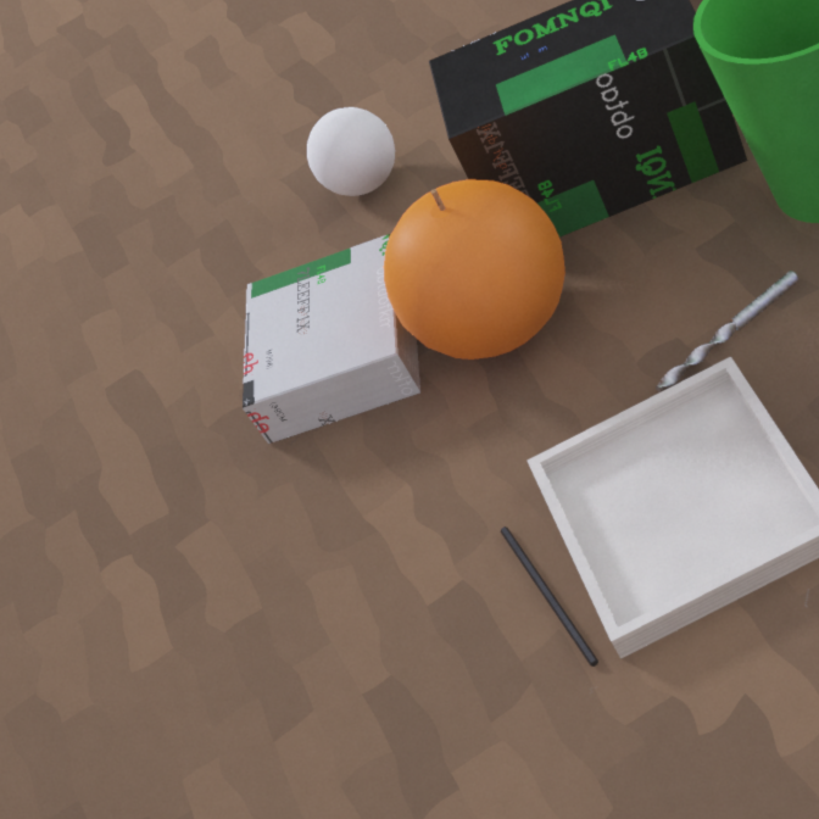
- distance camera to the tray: 59 cm
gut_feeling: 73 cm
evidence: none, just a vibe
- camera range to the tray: 59 cm
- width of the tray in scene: 9.2 cm
